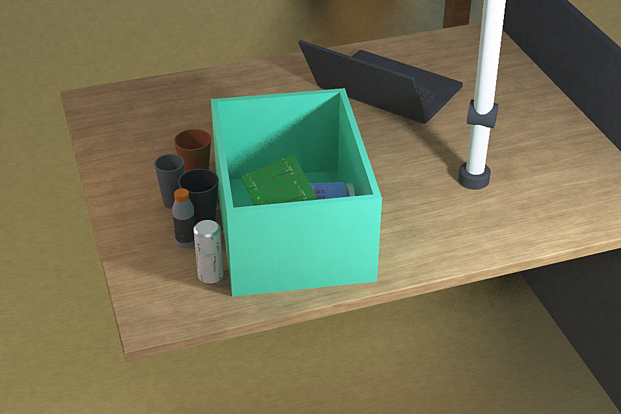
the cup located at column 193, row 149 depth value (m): 2.33
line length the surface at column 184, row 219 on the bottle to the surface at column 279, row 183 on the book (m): 0.22
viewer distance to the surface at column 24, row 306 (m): 2.97
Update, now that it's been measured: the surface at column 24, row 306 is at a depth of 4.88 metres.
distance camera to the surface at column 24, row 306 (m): 4.88
